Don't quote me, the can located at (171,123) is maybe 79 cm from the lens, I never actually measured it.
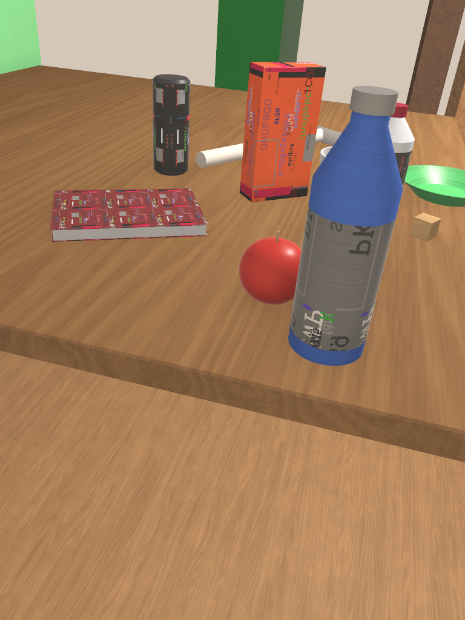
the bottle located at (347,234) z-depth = 37.7 cm
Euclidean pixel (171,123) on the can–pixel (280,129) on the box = 16.6 cm
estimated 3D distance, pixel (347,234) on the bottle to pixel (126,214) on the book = 33.4 cm
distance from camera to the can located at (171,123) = 76 cm
